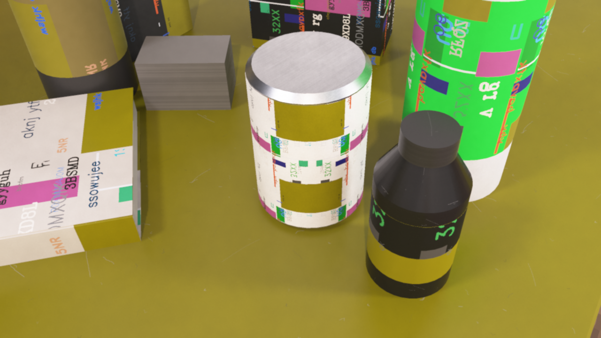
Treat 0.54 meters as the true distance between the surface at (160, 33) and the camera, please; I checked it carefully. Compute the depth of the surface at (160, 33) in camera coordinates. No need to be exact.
0.54 meters

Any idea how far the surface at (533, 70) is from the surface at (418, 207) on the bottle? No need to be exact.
0.12 meters

